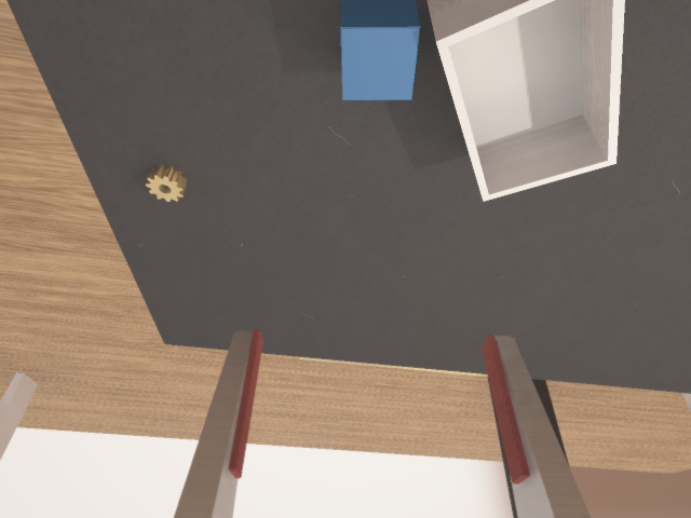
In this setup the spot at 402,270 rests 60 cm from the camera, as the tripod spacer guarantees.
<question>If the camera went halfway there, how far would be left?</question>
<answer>30 cm.</answer>
